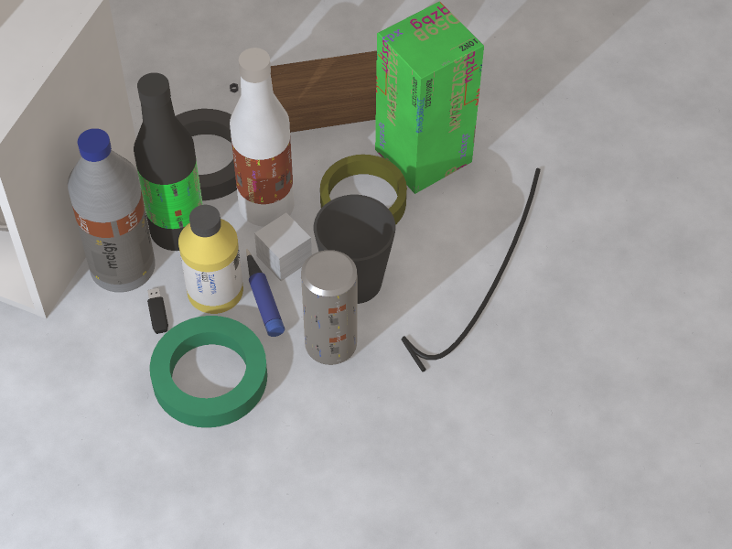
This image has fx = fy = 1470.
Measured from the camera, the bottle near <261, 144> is 1.47 m away.
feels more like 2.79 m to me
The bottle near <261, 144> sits 1.47 m from the camera.
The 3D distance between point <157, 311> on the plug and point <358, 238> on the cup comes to 0.22 m.
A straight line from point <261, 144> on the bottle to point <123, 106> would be 0.16 m long.
